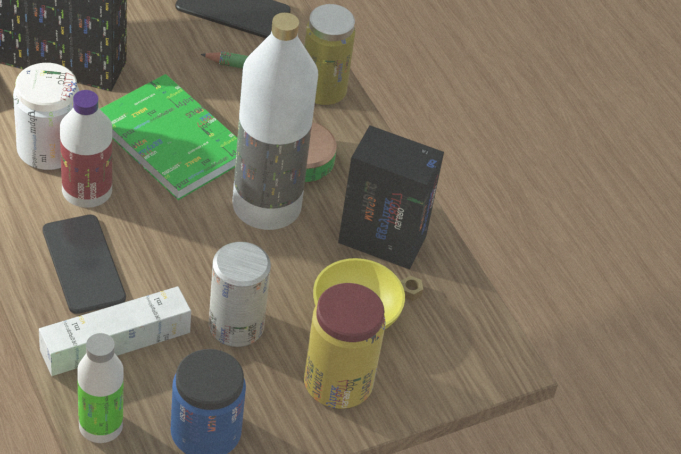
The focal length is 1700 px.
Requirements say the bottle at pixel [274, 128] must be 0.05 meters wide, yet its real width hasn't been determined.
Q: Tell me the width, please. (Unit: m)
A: roughly 0.09 meters
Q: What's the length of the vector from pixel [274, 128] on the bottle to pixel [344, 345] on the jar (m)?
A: roughly 0.29 meters
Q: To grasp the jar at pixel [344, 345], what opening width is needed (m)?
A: roughly 0.08 meters
